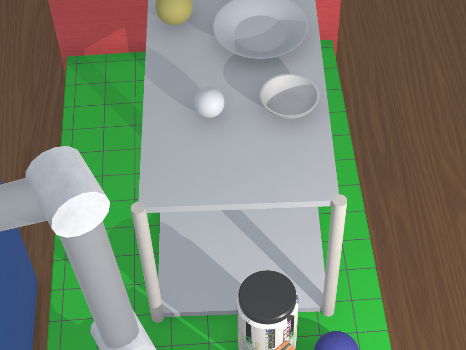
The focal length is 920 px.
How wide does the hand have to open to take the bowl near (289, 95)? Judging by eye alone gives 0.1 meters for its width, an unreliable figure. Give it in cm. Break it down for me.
Depth ~ 129.0 cm
Edges: (260, 93), (318, 98)
Span in pixels = sqrt((318 - 260)**2 + (98 - 93)**2) = 58 px
Actual span = depth * span in pixels / focal length = 129.0 * 58 / 920 = 8.1 cm
